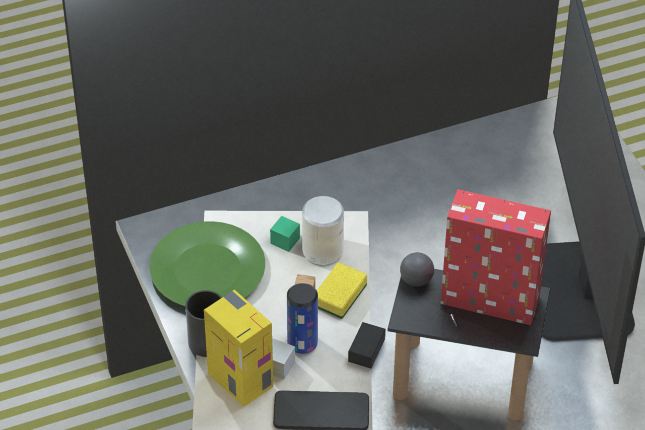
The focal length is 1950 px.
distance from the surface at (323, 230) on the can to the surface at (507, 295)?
1.4 feet
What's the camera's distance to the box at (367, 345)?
11 feet
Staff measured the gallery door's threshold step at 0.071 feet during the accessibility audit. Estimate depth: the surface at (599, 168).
10.5 feet
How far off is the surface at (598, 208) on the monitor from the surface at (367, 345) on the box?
1.5 feet
